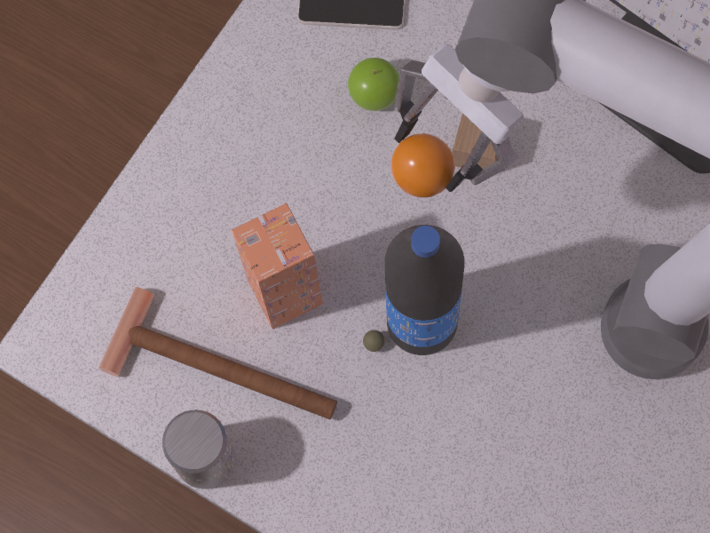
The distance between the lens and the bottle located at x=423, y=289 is 6 ft.
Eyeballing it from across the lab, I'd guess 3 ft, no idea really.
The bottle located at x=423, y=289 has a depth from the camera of 6 ft.
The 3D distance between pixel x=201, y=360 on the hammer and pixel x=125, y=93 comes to 4 ft.
